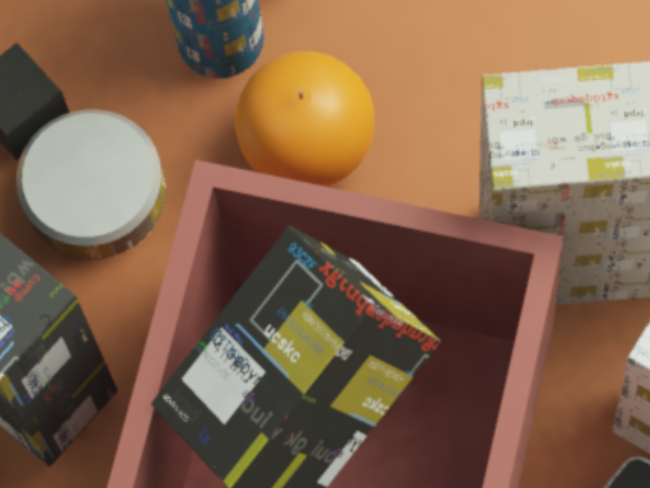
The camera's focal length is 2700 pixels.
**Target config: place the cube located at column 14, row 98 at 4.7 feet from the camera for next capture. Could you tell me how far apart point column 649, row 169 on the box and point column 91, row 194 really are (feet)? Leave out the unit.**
1.2

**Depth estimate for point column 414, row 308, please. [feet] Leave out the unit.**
5.1

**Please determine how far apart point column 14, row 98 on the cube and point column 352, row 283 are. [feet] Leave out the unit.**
1.1

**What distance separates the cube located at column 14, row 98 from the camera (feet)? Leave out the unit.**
5.2

